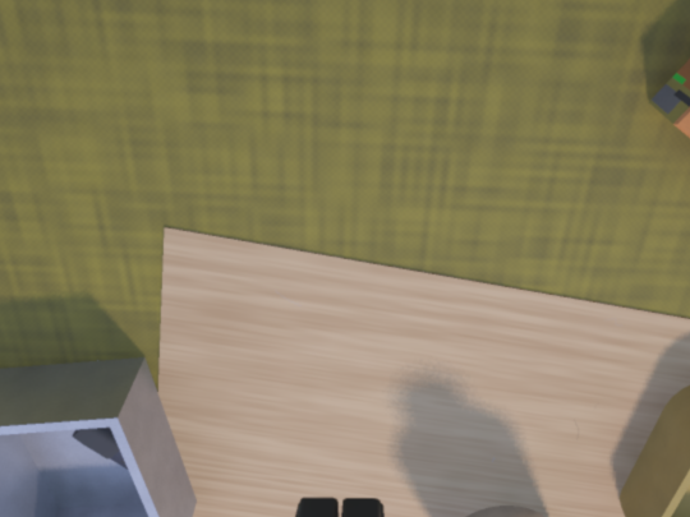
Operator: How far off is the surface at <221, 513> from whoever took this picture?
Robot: about 35.9 cm
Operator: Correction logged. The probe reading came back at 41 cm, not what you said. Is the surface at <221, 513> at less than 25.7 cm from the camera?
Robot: no
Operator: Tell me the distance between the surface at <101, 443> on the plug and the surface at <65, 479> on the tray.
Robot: about 5.1 cm
